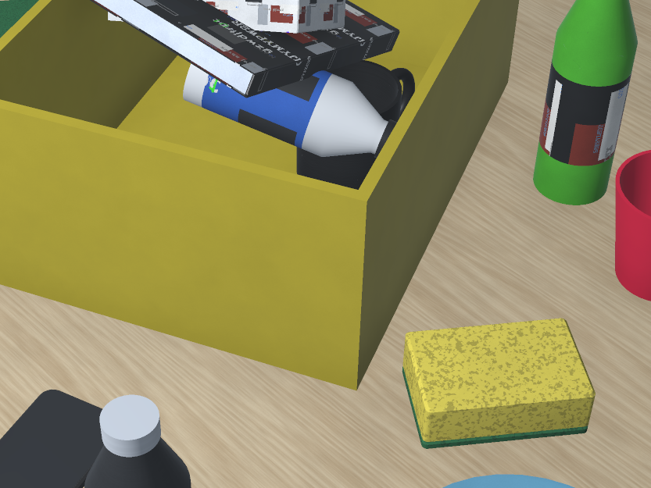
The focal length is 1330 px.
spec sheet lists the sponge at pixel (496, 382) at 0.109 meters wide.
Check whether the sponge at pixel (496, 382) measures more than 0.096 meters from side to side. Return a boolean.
True
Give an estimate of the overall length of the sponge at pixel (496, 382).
0.161 meters
